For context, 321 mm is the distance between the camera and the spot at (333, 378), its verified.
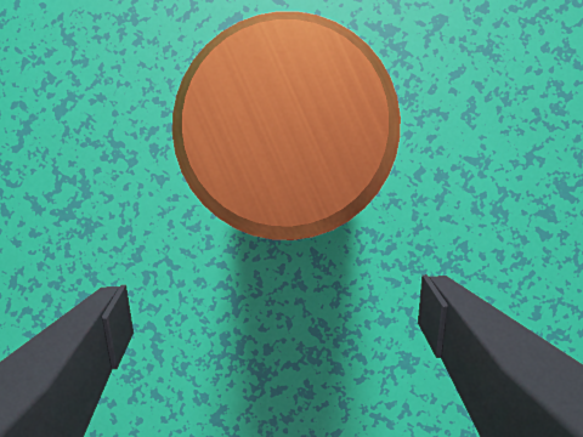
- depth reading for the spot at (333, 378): 321 mm.
